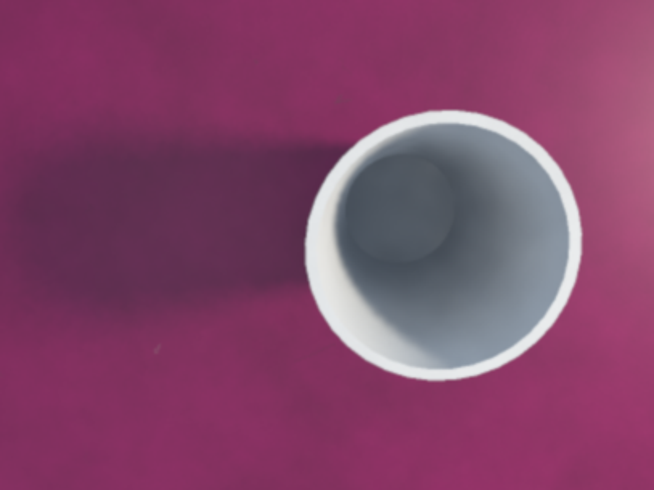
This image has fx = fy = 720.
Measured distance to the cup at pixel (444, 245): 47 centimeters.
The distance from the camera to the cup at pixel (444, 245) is 47 centimeters.
